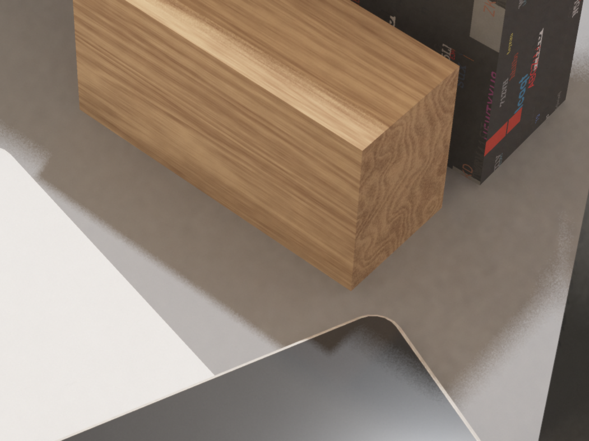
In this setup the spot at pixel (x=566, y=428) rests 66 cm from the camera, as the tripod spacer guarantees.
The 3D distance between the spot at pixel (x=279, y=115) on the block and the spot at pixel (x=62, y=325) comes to 10.8 cm.
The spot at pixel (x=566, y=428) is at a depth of 66 cm.
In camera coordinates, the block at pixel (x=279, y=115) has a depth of 74.8 cm.
